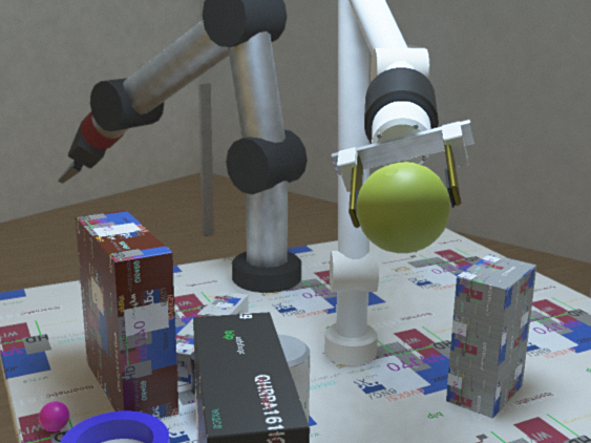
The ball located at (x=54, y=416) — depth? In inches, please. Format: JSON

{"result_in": 30.9}

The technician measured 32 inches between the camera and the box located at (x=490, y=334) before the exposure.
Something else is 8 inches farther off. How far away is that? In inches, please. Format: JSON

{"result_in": 40}

